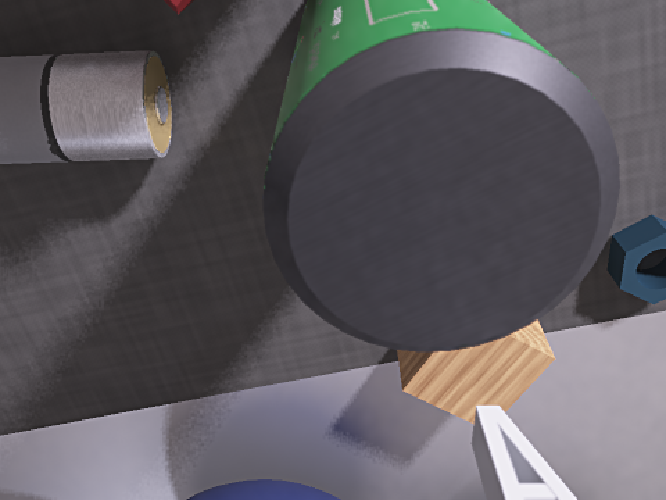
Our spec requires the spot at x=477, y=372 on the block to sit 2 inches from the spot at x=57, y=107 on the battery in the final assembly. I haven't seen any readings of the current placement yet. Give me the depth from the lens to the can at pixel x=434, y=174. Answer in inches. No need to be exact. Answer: 4 inches.
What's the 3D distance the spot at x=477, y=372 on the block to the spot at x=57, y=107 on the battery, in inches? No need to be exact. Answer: 6 inches.
